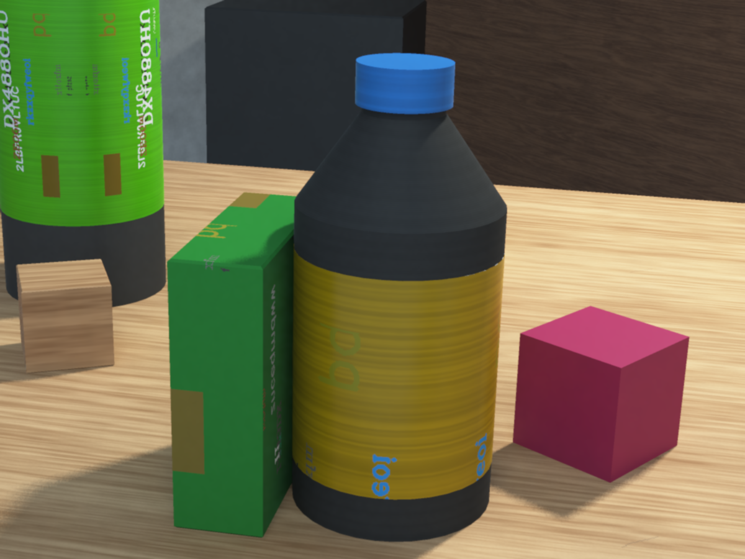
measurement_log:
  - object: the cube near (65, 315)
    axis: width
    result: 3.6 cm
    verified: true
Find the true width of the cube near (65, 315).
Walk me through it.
True size = 3.6 cm (your figure)
Answer: 3.6 cm
